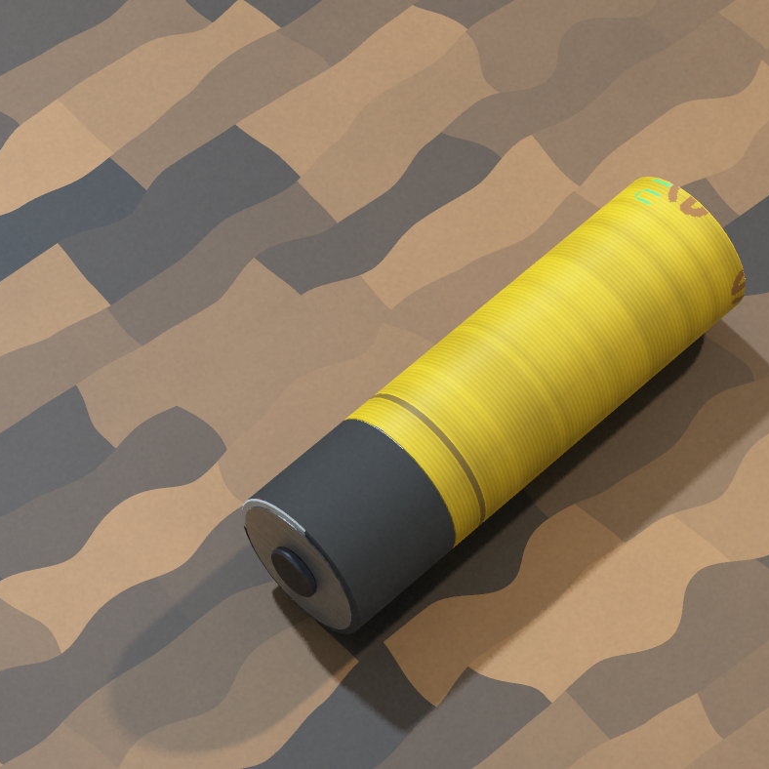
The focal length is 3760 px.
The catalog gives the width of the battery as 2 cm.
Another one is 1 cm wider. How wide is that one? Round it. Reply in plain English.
It works out to 3 cm.
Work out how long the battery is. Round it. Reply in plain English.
7 cm end to end.
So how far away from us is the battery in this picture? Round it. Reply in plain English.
45 cm.
